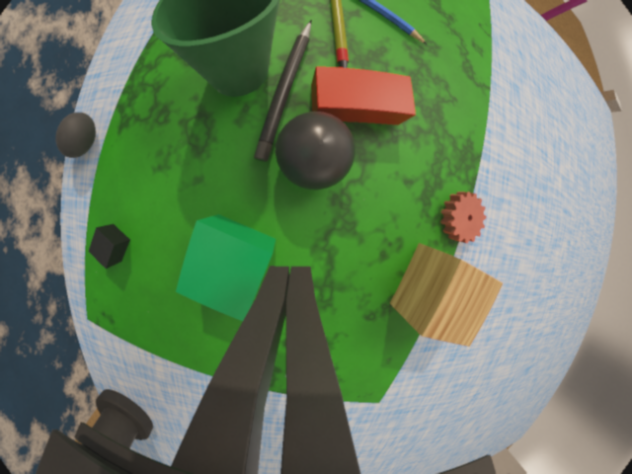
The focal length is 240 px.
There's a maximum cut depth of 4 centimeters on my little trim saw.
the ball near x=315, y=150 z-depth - 12.6 centimeters
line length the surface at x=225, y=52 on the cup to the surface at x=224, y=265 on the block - 11.7 centimeters
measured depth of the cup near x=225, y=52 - 8.8 centimeters
